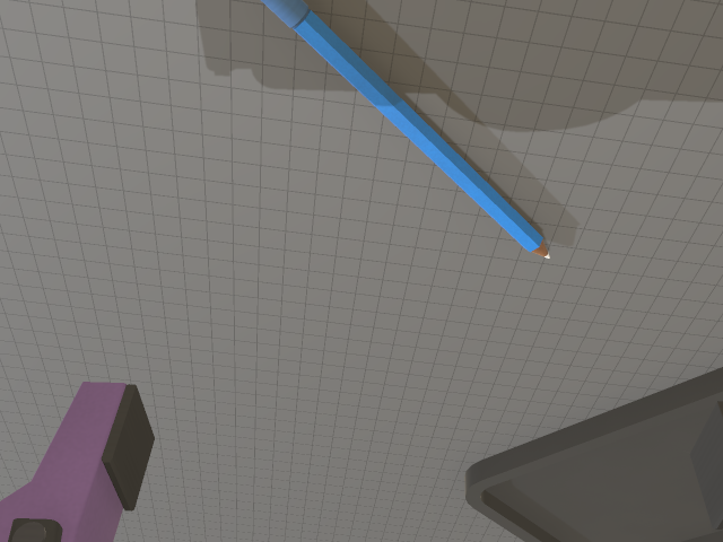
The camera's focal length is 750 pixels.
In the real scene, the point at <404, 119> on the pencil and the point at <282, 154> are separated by 4.8 cm, point to point.
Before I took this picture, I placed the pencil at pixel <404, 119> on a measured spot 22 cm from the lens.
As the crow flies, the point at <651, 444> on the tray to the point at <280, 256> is 19.4 cm.
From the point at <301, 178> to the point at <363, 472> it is 18.7 cm.
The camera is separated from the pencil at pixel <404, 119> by 22 cm.
